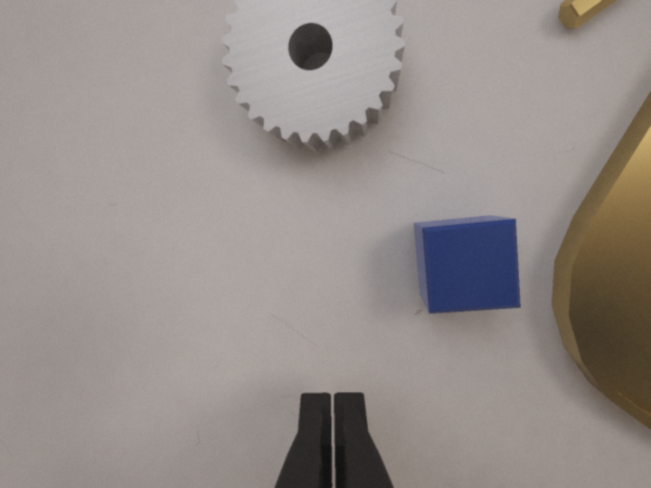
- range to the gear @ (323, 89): 3.9 inches.
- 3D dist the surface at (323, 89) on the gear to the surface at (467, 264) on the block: 2.3 inches.
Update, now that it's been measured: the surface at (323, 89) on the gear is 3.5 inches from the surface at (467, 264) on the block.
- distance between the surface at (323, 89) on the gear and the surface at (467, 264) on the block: 3.5 inches.
